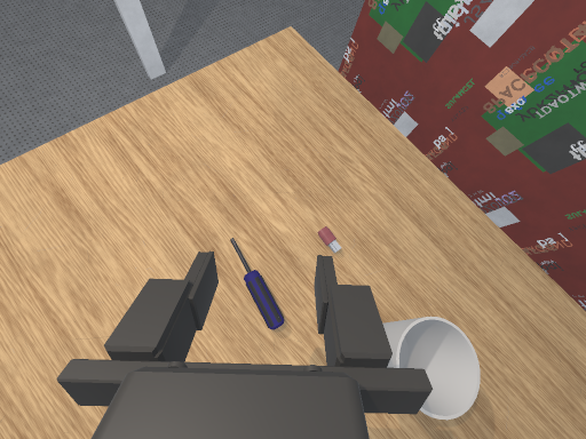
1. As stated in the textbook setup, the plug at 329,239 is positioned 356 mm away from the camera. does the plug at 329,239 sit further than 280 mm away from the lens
yes
